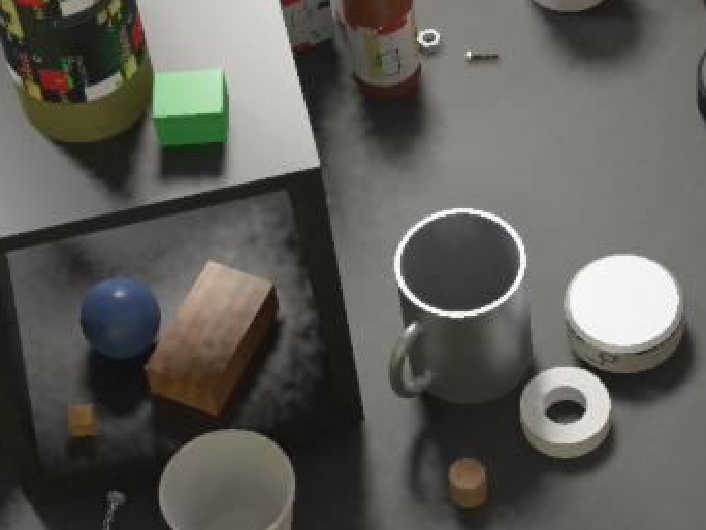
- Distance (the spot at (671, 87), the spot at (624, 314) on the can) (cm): 24
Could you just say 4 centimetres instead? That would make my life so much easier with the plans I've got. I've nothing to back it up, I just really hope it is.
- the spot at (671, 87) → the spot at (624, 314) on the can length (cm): 24
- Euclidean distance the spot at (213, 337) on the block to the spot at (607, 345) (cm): 28
